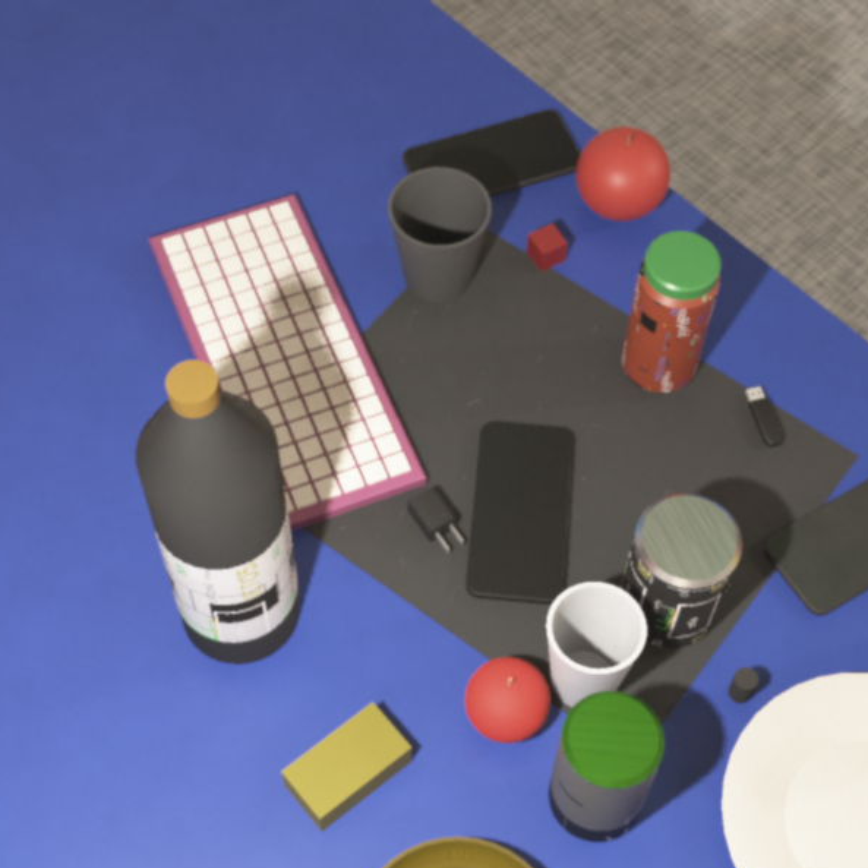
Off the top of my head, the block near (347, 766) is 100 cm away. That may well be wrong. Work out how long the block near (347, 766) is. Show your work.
Distance ≈ 110.5 cm
Edges: (298, 804), (394, 729)
Size in pixels = √((394 − 298)² + (804 − 729)²) = 122 px
Focal length ≈ 1610 px
True size = distance × size in pixels ÷ focal length = 110.5 × 122 ÷ 1610 = 8.4 cm
